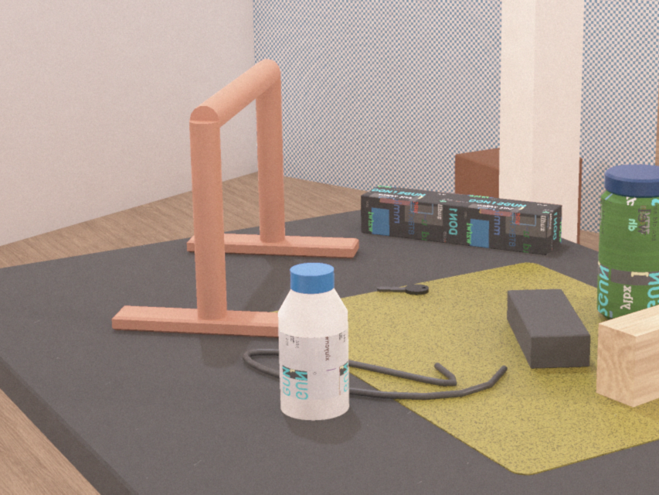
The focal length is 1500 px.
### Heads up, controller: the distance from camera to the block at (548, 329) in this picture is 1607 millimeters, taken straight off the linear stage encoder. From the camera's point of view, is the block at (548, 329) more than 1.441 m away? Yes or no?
Yes

